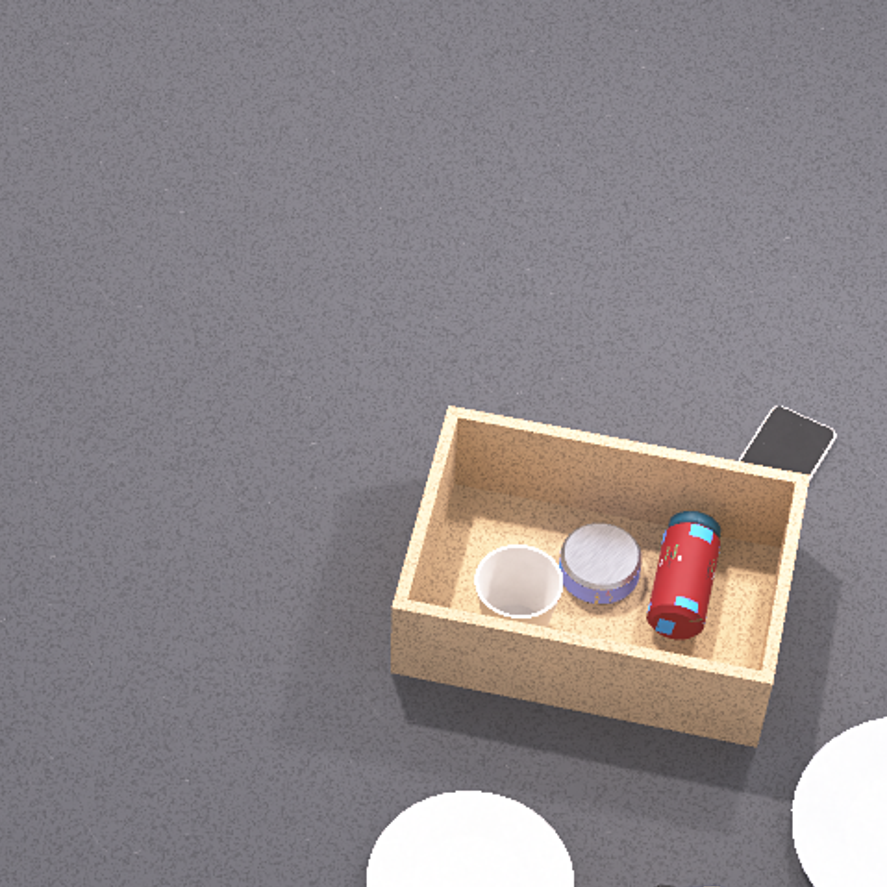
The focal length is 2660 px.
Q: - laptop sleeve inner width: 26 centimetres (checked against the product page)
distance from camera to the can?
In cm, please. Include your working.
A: Physical size: about 8.3 cm
Endpoints: (560, 562), (639, 562)
Apparent size = 639 - 560 = 79 px
Distance from the camera = focal length * physical size / apparent size = 2660 * 8.3 / 79 = 279.5 cm
